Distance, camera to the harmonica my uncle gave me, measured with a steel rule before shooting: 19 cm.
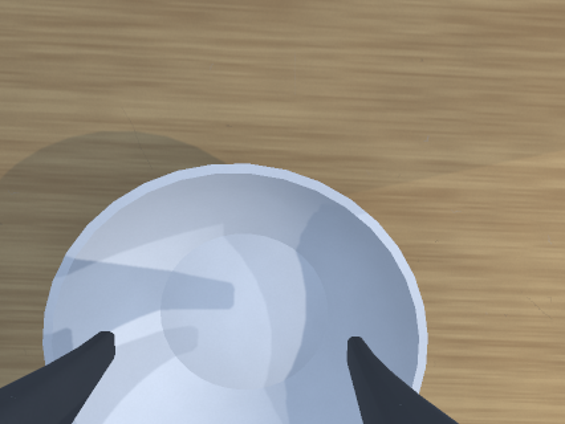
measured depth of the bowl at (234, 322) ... 17.3 cm
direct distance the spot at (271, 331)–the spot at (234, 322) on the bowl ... 1.6 cm
